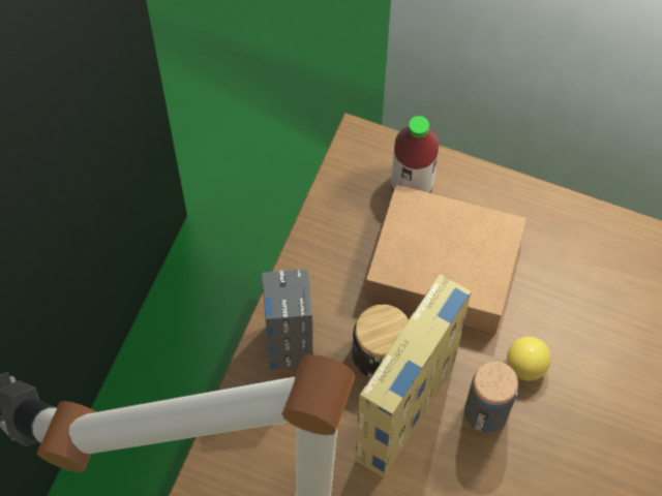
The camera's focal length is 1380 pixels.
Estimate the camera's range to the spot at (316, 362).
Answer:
1.34 m
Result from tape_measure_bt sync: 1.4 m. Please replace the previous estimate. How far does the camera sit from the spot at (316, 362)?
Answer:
1.4 m
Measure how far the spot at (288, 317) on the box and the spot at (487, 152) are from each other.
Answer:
0.98 m
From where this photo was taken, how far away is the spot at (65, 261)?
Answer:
2.45 m
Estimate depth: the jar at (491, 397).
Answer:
2.05 m
